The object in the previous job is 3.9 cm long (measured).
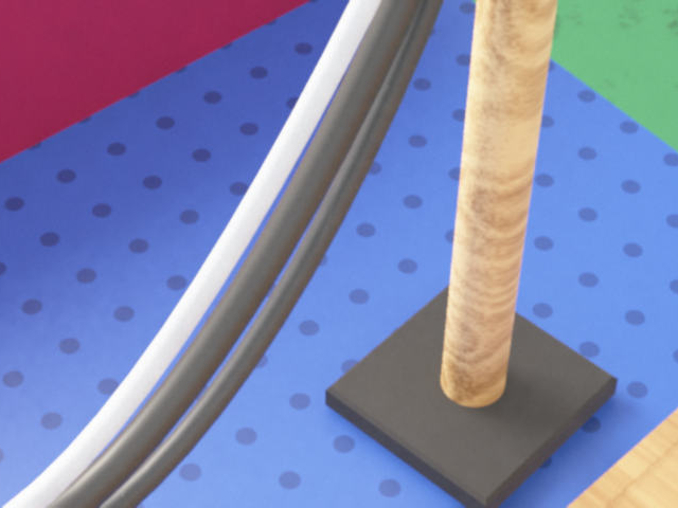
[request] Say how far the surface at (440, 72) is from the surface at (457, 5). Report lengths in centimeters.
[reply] 5.9
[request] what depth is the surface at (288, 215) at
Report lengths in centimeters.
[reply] 63
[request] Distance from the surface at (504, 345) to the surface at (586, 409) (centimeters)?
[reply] 5.7
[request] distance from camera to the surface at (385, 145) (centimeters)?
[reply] 97.6
